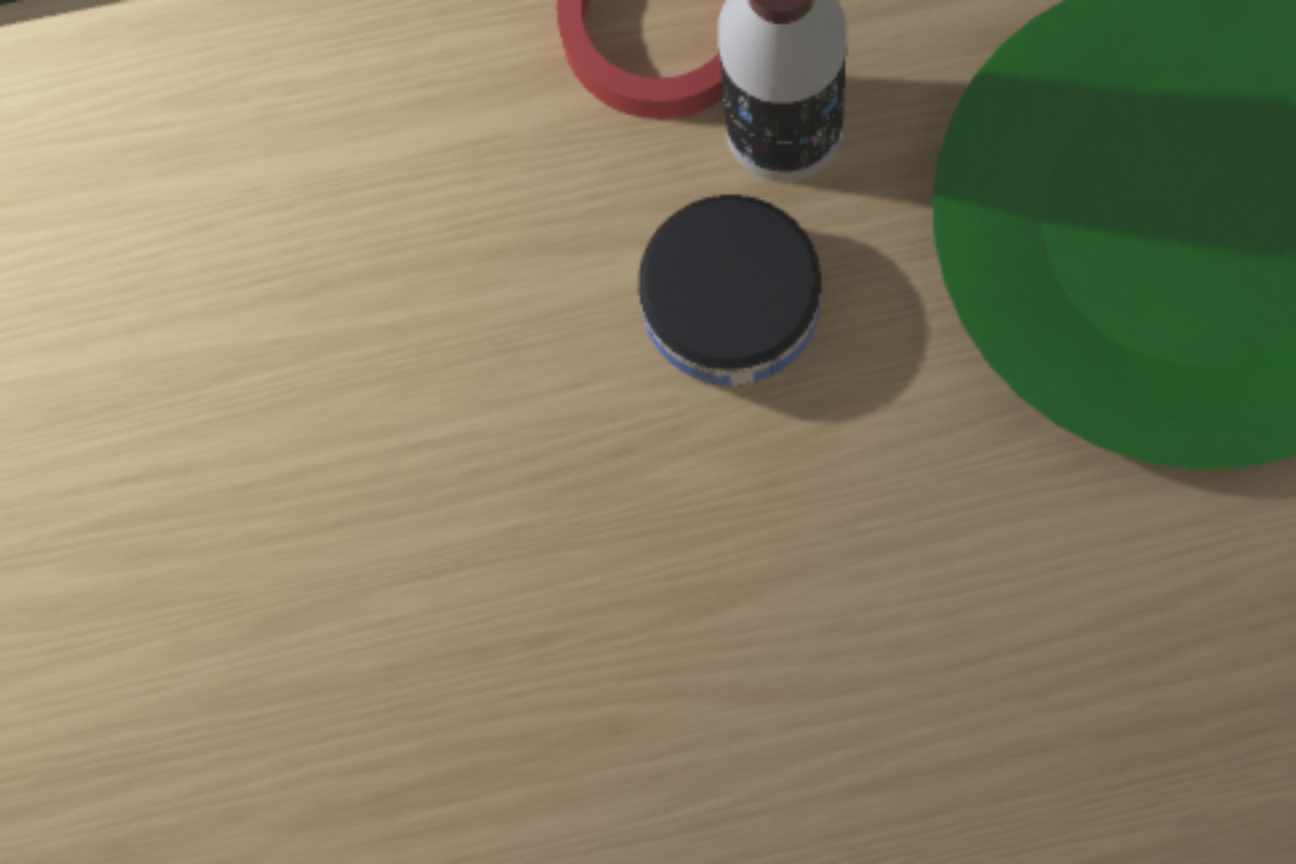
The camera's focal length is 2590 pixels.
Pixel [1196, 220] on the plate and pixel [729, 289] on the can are 22.8 cm apart.
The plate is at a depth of 123.3 cm.
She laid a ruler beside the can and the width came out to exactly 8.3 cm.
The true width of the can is 8.3 cm.
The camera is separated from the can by 118.4 cm.
